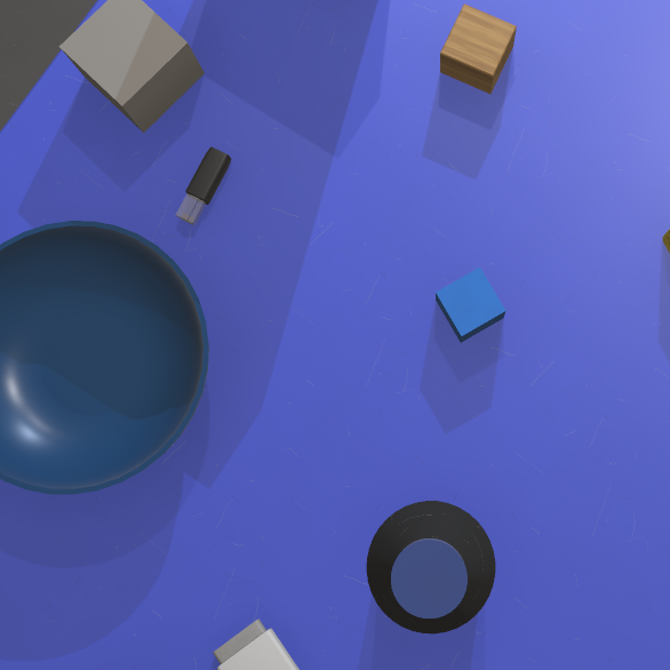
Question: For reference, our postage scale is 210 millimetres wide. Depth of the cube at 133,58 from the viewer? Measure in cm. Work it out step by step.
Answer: Actual size ~ 7.0 cm
Edge pixels: (91, 15), (176, 100)
Size in pixels = sqrt((176 - 91)**2 + (100 - 15)**2) = 120 px
Focal length ~ 1240 px
Distance from the camera = focal length * actual size / size in pixels = 1240 * 7.0 / 120 = 72.3 cm
